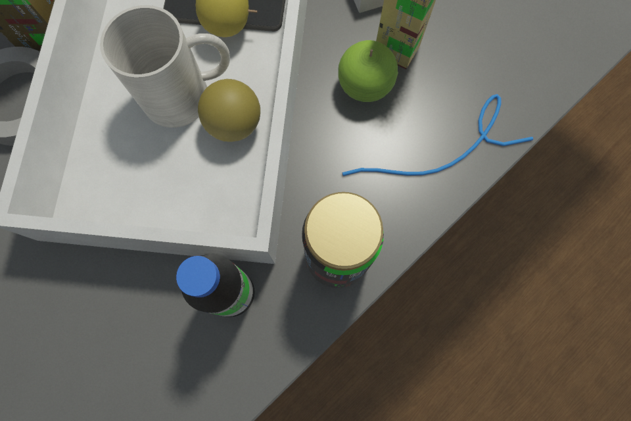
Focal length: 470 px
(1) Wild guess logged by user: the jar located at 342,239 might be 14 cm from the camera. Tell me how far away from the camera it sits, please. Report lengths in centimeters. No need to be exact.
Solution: 37 cm
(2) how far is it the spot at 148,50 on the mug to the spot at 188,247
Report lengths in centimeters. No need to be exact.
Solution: 23 cm
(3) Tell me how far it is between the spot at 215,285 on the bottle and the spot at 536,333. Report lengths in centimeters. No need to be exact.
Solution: 126 cm
